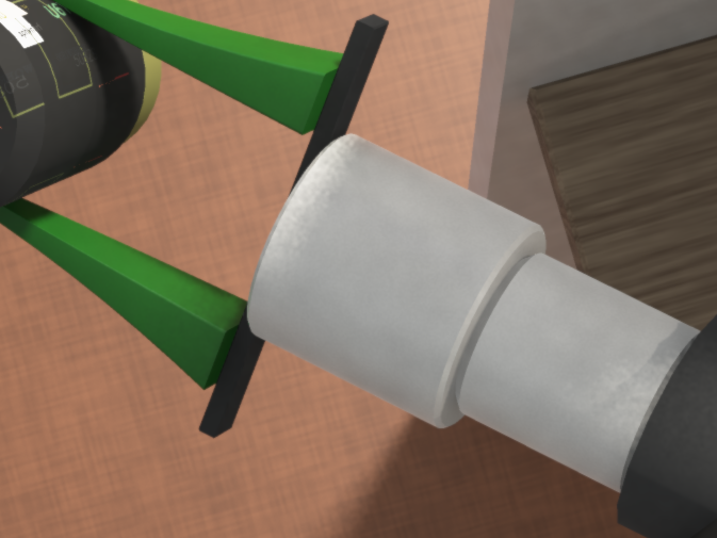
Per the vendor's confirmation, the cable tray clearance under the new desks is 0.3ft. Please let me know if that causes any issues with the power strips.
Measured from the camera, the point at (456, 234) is 4.3ft away.
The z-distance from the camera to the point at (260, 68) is 4.4ft.
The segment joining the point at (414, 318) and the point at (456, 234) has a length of 0.1ft.
